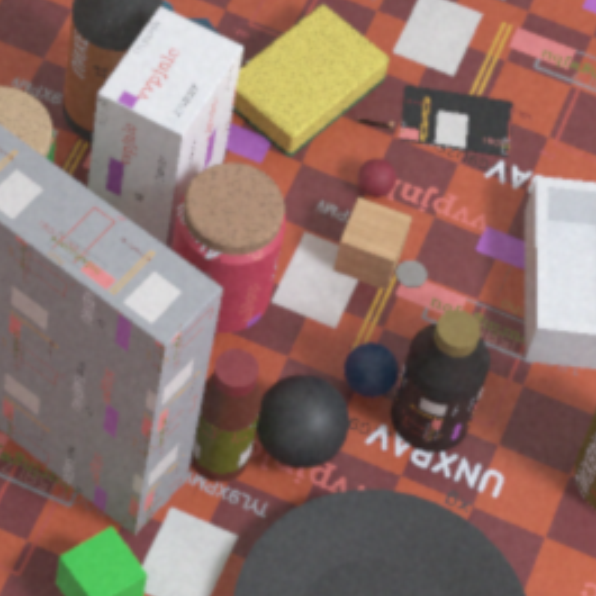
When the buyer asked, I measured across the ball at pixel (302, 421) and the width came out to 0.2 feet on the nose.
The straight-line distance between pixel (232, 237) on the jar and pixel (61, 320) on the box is 0.6 feet.
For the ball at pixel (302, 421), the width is 0.2 feet.
